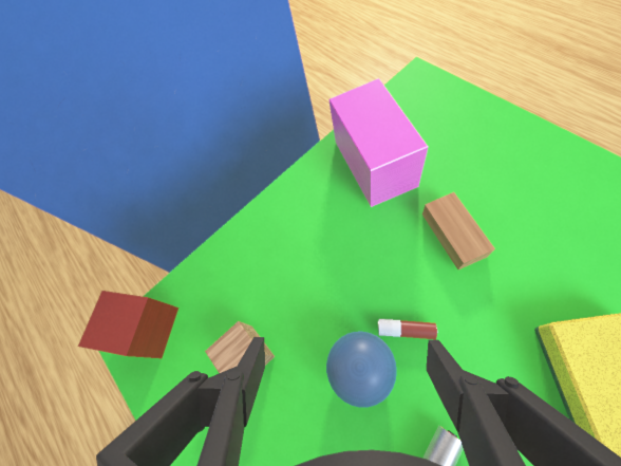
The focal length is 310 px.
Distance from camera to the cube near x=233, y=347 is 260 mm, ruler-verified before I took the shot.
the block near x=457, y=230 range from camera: 280 mm.
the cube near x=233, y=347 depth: 260 mm.
